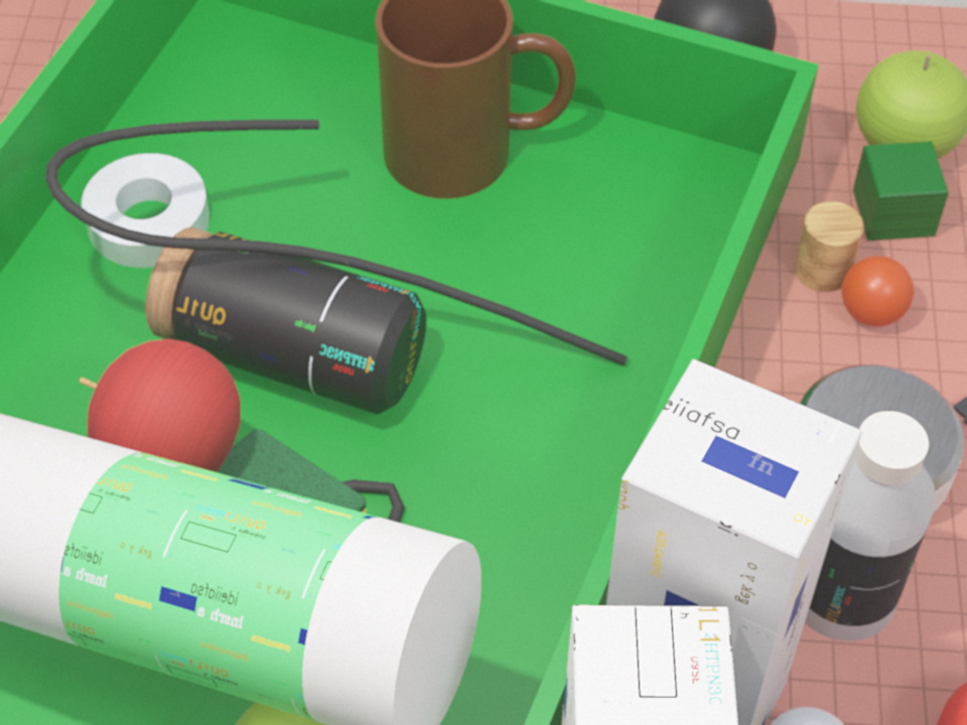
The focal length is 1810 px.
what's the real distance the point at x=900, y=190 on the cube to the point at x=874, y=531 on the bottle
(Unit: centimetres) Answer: about 26.9 cm
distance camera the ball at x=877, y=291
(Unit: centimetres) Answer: about 97 cm
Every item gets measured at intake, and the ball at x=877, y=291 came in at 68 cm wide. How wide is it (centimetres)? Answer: Roughly 3.7 cm. The 68 cm figure must have the wrong number or unit.
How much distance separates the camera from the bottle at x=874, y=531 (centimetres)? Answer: about 80.6 cm
